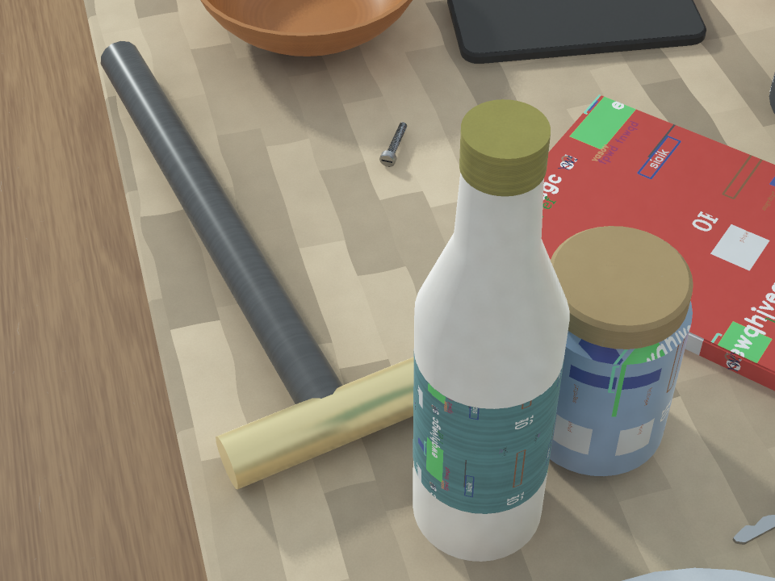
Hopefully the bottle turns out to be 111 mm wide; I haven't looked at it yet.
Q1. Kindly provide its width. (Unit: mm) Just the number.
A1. 58

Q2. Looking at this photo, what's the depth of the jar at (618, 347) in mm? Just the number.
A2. 541

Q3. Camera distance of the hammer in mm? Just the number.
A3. 657

